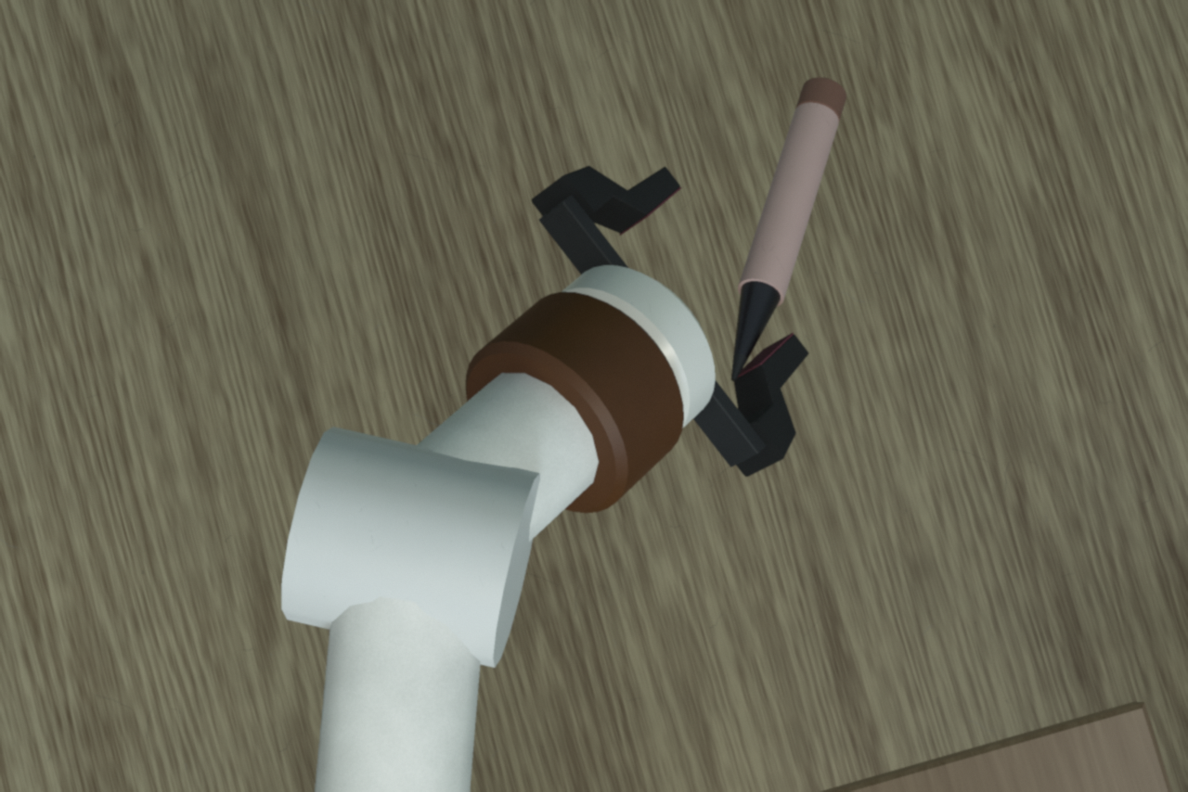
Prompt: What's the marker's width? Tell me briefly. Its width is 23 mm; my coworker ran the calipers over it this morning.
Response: You said it's 23 mm.

